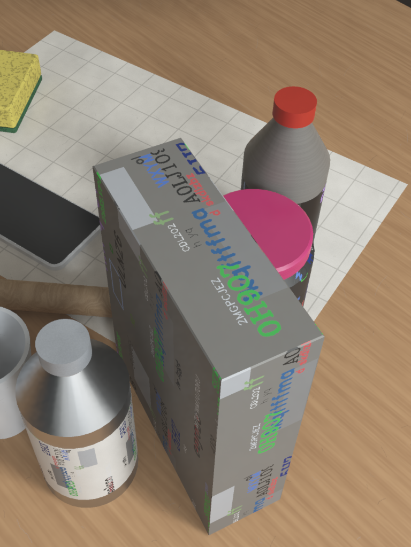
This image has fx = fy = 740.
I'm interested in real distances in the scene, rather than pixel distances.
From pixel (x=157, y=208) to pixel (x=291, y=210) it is 14.9 cm.
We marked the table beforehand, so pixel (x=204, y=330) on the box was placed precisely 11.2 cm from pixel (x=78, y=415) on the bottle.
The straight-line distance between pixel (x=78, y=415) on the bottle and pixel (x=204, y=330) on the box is 11.2 cm.
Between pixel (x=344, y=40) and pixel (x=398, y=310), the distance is 38.5 cm.
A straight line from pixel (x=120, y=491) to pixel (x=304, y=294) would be 19.1 cm long.
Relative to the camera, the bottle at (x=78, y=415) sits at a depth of 42.3 cm.
